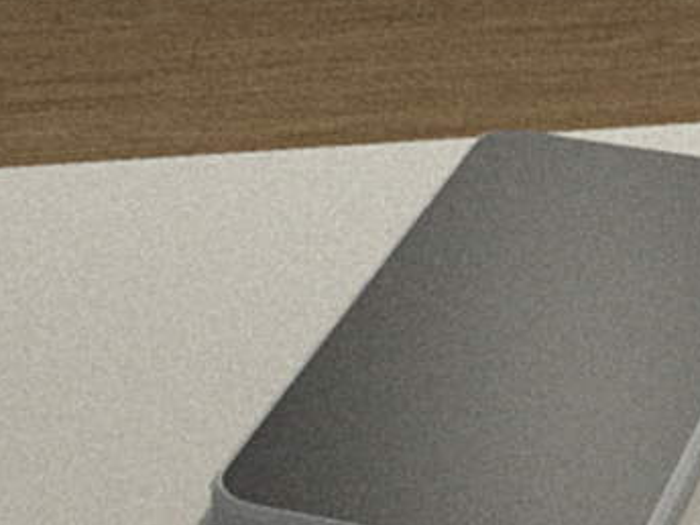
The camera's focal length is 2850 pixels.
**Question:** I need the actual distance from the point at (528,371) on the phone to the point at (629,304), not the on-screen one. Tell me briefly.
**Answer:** It comes to 32 millimeters.

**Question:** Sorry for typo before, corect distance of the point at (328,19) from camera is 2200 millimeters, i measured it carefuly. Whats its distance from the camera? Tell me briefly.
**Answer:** It's 2200 millimeters away.

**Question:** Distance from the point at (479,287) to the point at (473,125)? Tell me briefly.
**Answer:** I get 1502 millimeters.

